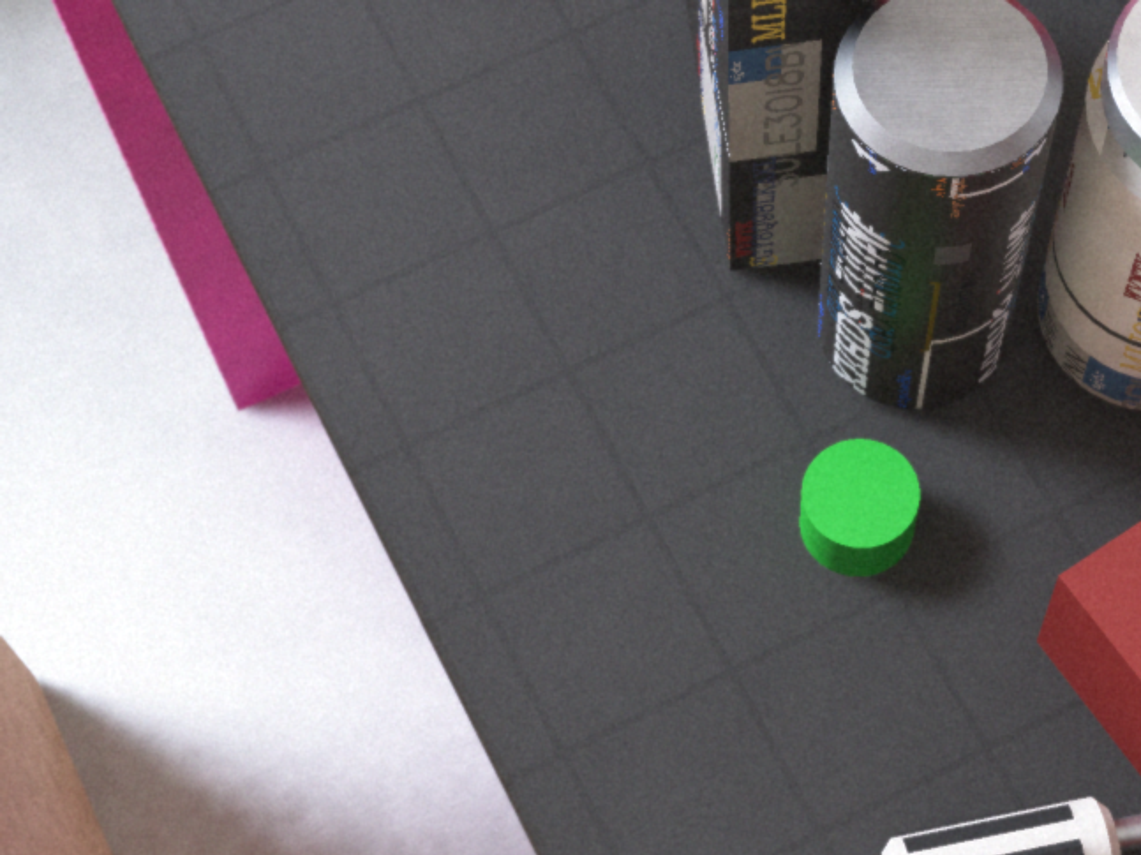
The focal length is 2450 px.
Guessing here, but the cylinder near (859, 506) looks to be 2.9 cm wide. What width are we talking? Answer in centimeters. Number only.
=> 3.1
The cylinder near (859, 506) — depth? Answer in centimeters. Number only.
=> 64.5
